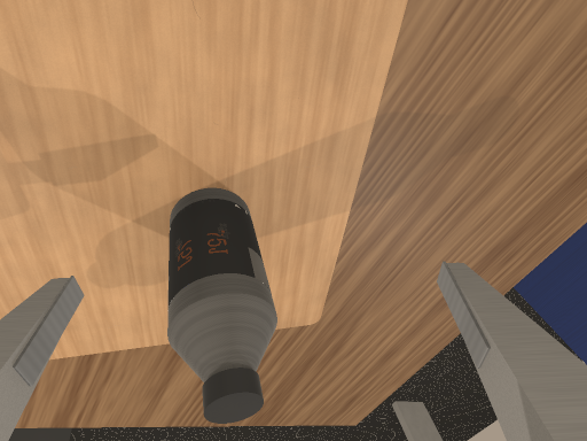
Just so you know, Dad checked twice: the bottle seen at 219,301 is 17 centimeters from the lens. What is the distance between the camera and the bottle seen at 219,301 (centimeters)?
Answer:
17
